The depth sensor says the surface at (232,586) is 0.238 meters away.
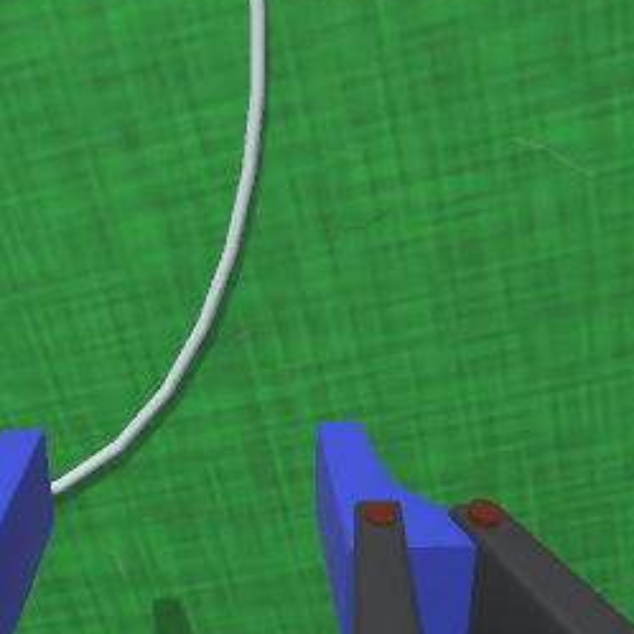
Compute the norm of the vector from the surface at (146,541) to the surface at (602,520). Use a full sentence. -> Going straight from the surface at (146,541) to the surface at (602,520) covers 0.154 meters.
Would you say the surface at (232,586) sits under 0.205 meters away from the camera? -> no
